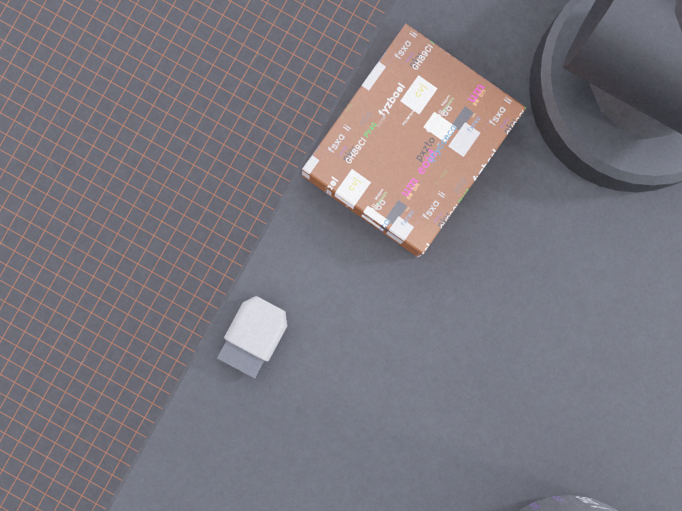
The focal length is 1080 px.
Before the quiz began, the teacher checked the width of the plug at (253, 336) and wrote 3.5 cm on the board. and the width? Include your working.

Real size ≈ 3.5 cm (as stated)
No estimate is needed, so the answer is 3.5 cm.
